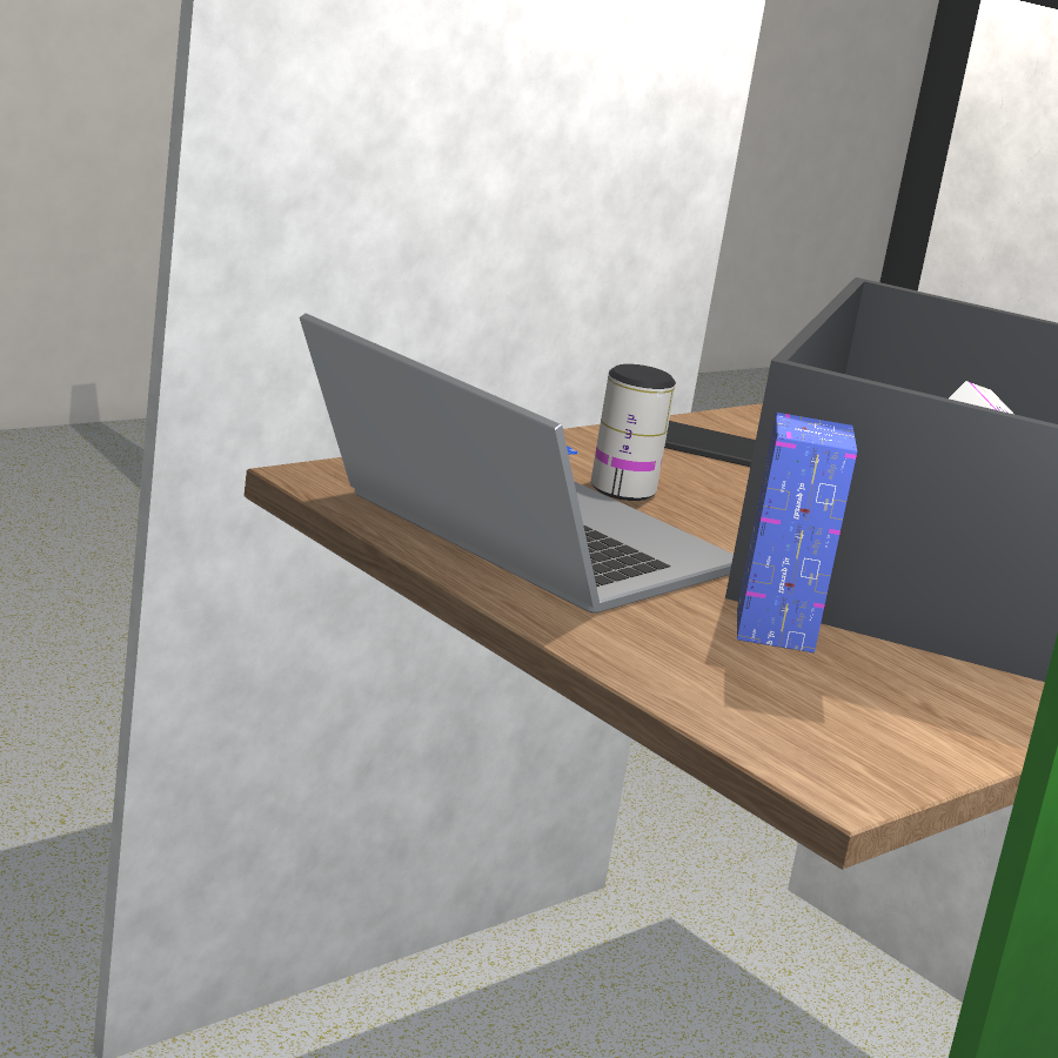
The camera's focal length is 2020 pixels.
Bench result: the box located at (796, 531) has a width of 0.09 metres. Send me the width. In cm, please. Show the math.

True size = 9.0 cm (your figure)
So the width is 9.0 cm.
